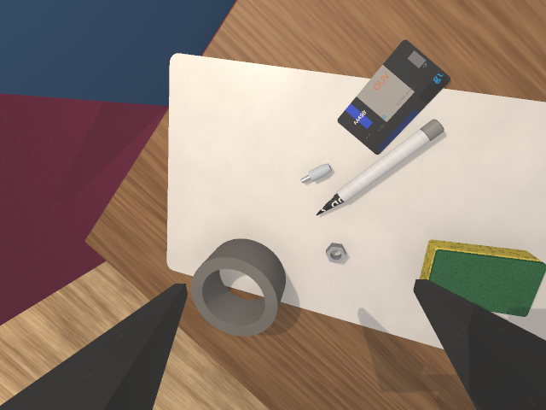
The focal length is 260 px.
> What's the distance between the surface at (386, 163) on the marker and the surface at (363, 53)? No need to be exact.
10cm
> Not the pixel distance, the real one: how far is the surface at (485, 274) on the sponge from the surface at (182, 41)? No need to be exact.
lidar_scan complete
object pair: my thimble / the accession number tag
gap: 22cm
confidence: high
89cm
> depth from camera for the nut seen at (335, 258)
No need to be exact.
30cm
